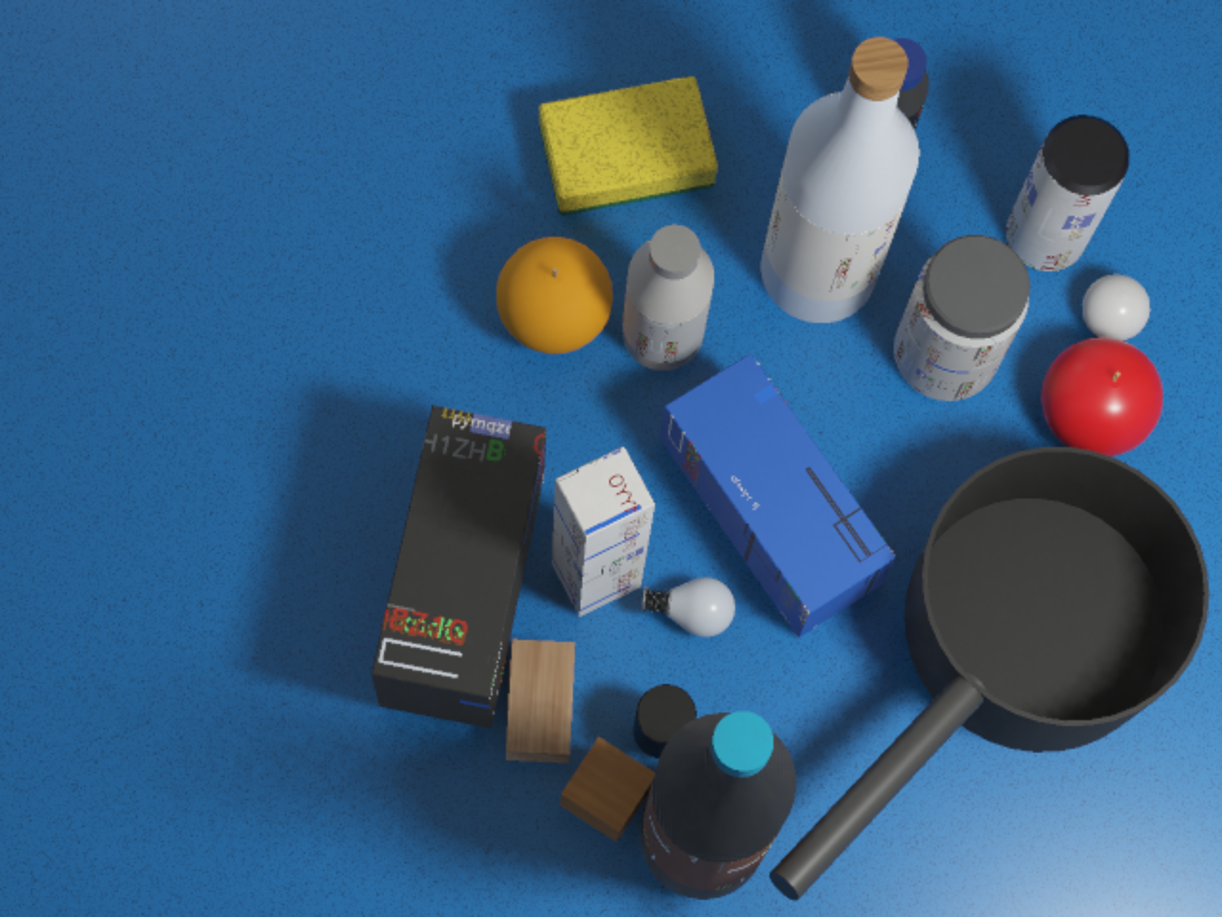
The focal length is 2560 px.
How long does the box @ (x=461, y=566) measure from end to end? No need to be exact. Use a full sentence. The true length of the box @ (x=461, y=566), not its pixel size, is 0.2 m.
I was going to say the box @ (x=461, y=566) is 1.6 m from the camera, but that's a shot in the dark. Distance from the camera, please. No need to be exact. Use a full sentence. In camera coordinates, the box @ (x=461, y=566) has a depth of 1.5 m.
